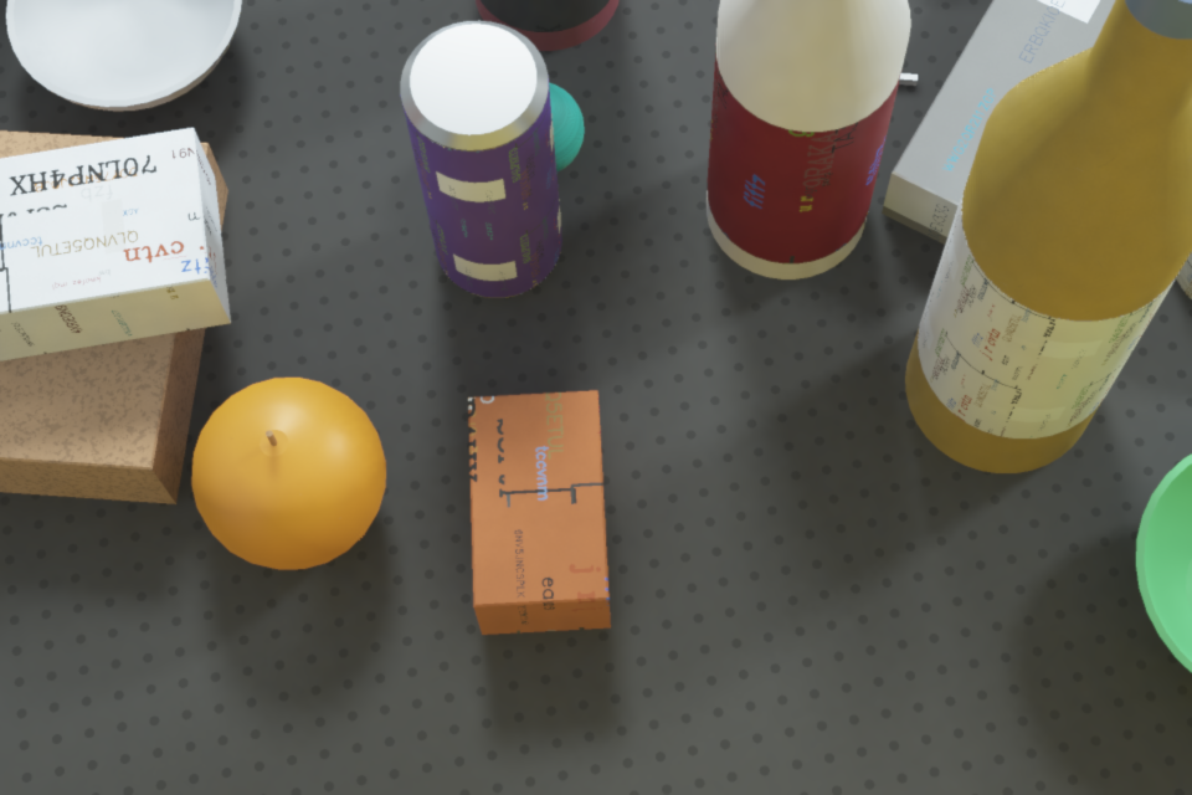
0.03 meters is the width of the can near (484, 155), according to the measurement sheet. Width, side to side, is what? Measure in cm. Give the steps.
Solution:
Physical size ~ 3.0 cm (your figure)
There's nothing to calculate: the width is 3.0 cm.
